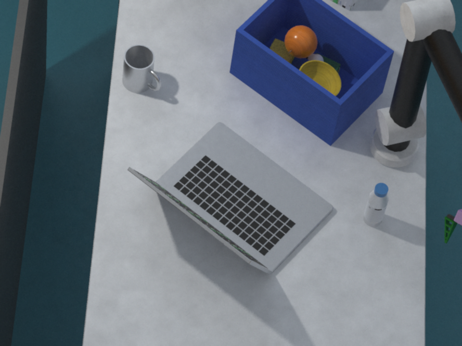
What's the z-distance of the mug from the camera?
449 centimeters
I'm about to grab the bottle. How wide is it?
4 centimeters
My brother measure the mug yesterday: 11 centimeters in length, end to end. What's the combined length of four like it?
44 centimeters
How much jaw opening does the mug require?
7 centimeters
